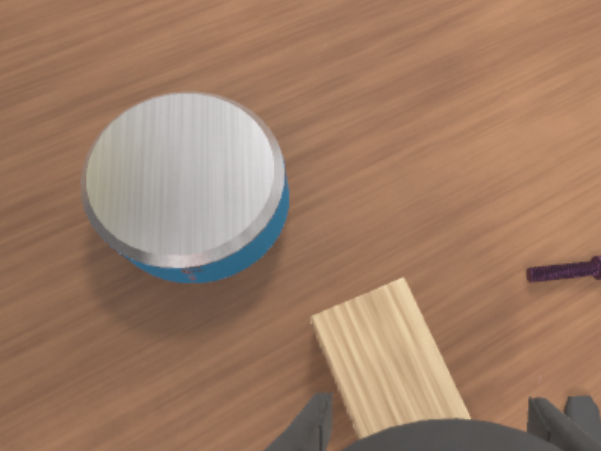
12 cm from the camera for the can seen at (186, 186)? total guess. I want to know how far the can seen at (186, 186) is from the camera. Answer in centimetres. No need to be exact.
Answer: Close to 23 cm.
